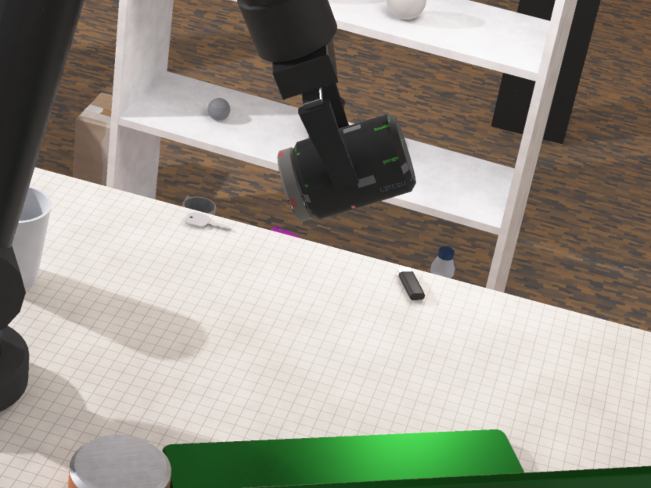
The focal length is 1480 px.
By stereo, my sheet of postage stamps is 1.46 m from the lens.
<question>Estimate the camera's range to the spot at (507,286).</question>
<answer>3.02 m or so.</answer>
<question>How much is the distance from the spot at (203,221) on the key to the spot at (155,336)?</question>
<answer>It's about 0.22 m.</answer>
